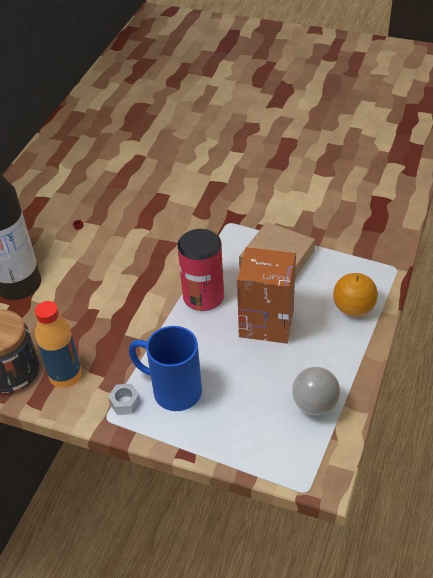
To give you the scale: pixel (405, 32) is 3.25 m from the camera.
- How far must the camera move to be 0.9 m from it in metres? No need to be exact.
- 2.35 m.
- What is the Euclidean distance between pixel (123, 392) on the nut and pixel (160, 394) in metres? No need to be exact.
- 0.07 m.
